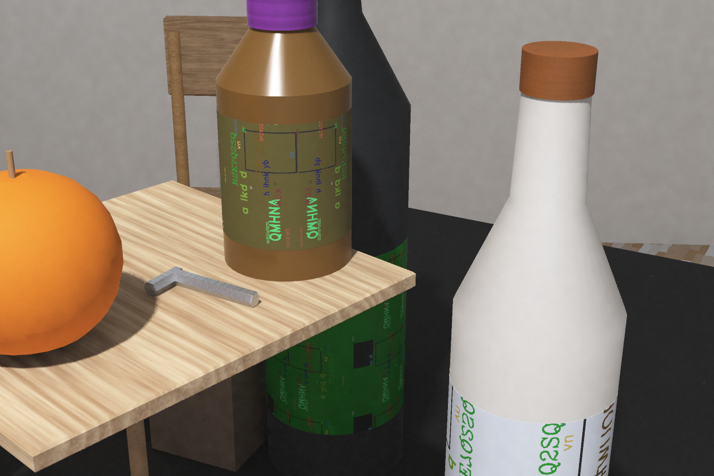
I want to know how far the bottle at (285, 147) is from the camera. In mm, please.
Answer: 426
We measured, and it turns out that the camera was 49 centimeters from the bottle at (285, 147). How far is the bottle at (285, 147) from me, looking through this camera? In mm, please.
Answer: 490
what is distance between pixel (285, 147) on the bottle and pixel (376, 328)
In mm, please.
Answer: 228
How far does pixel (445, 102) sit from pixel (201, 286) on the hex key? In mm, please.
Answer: 3088
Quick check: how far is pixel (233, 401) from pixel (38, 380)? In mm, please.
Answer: 302
